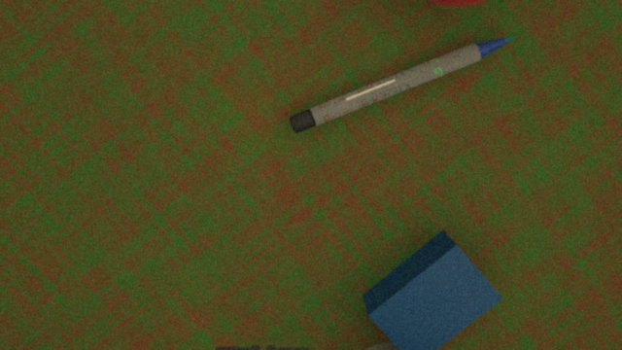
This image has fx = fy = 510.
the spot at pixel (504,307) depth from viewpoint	27 cm.
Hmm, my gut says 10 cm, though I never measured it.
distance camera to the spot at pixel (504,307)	27 cm.
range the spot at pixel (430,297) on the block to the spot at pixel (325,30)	14 cm.
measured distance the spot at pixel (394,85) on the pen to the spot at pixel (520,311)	14 cm.
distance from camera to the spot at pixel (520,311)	27 cm.
